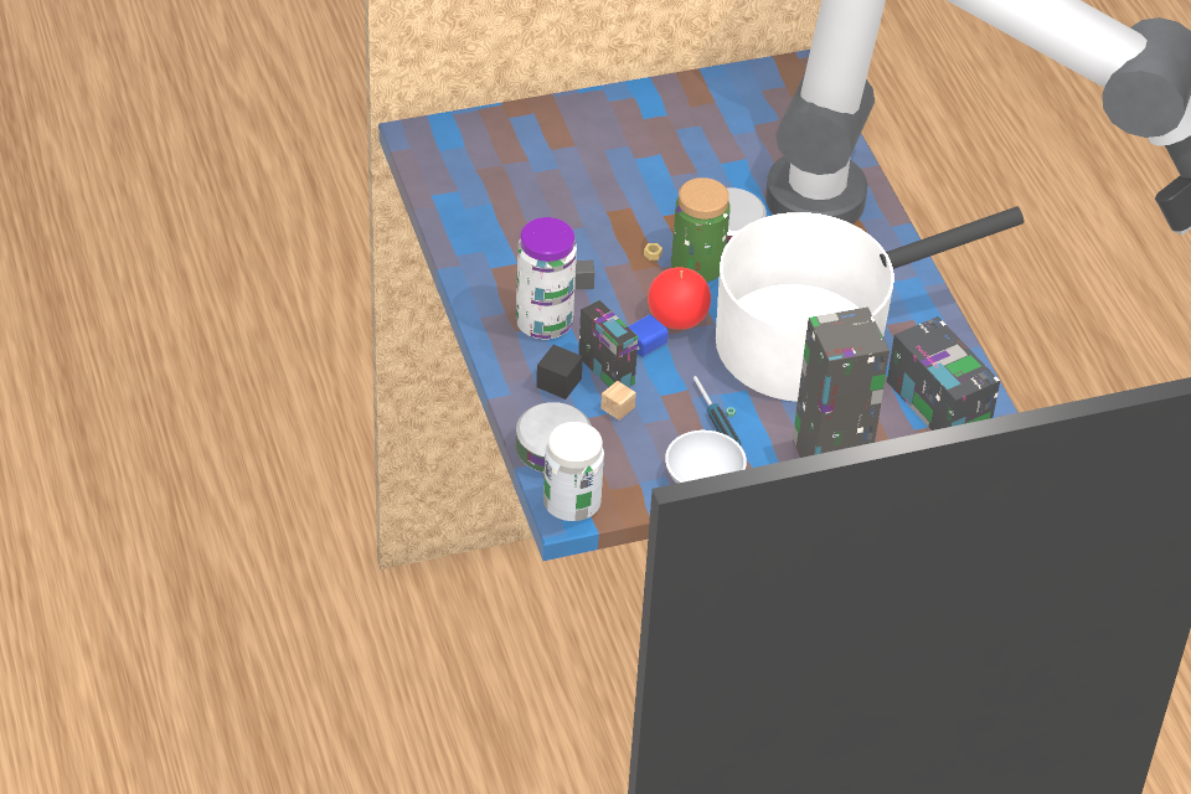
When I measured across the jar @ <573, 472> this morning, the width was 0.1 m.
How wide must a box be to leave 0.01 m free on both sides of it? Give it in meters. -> 0.12
